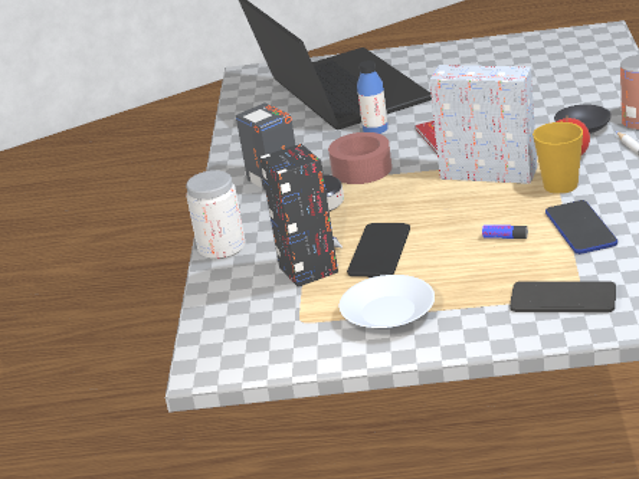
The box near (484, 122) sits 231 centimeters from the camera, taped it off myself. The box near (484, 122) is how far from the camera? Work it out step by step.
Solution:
Distance: about 231.0 cm (from the question)
Answer: 231.0 cm
